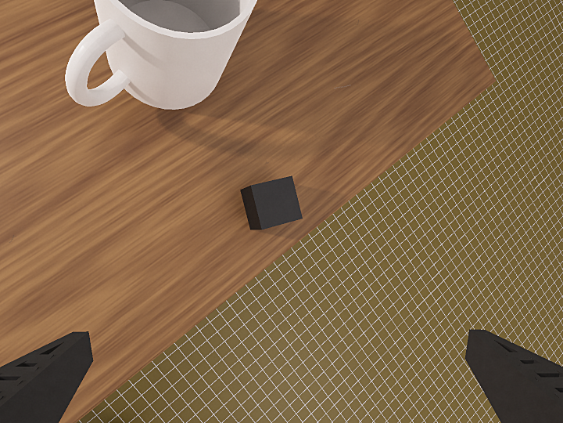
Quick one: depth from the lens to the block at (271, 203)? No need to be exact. approx. 11 inches
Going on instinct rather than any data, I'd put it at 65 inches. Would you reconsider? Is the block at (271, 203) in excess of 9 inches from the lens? yes
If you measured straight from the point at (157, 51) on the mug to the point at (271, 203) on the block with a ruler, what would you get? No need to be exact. approx. 5 inches
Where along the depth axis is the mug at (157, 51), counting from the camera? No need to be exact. approx. 8 inches
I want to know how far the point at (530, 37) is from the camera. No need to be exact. approx. 59 inches
